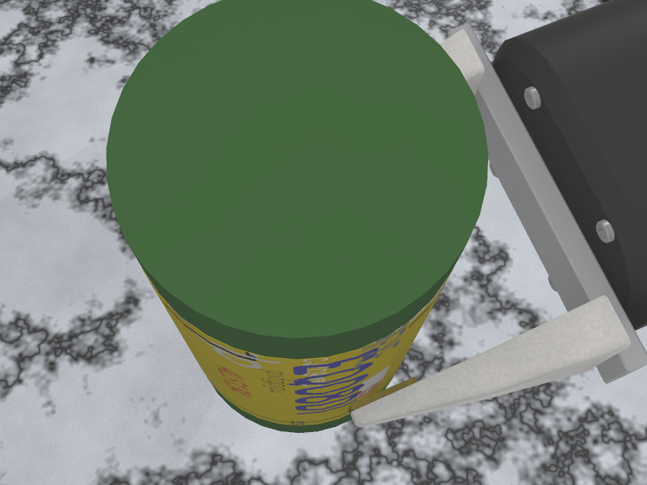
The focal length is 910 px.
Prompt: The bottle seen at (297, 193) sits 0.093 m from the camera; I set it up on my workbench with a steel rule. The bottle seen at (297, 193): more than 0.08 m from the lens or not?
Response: yes

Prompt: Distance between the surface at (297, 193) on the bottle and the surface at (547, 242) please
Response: about 0.073 m

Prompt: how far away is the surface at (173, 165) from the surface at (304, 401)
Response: about 0.048 m

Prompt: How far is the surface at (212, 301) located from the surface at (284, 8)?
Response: about 0.034 m

